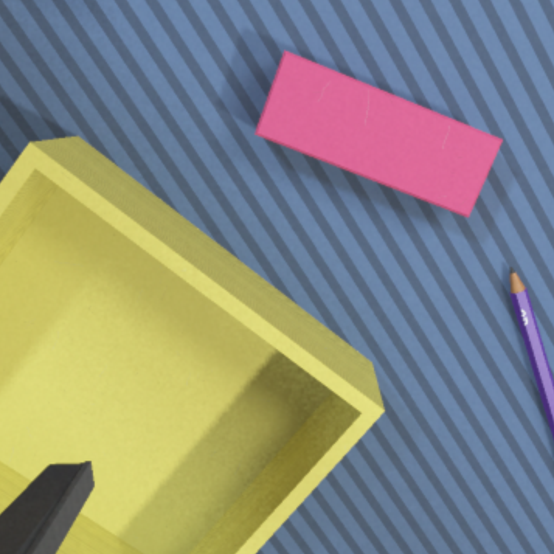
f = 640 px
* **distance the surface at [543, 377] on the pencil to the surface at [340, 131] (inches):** 6.7
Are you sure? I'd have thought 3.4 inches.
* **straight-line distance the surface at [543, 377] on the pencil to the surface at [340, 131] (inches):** 6.7
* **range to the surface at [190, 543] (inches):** 14.4
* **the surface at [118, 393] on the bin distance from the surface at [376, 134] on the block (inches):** 7.5
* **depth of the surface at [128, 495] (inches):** 14.2
